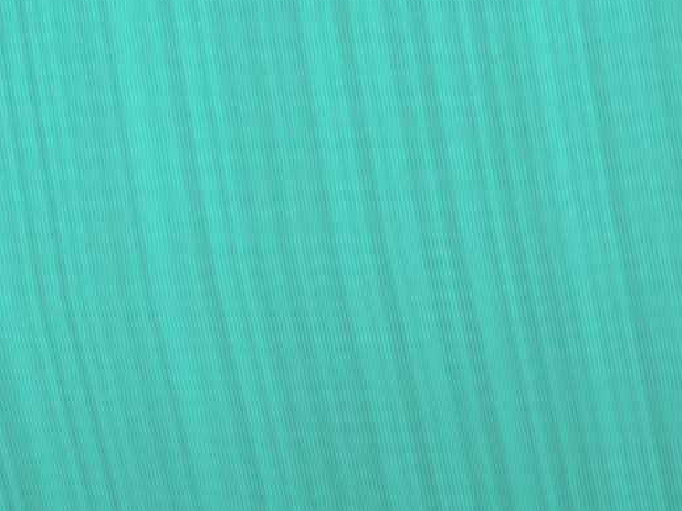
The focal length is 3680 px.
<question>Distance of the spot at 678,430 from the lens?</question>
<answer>27 centimetres</answer>
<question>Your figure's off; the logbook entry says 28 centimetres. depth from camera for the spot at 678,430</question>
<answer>28 centimetres</answer>
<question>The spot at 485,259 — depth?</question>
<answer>28 centimetres</answer>
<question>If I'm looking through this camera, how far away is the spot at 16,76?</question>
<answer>28 centimetres</answer>
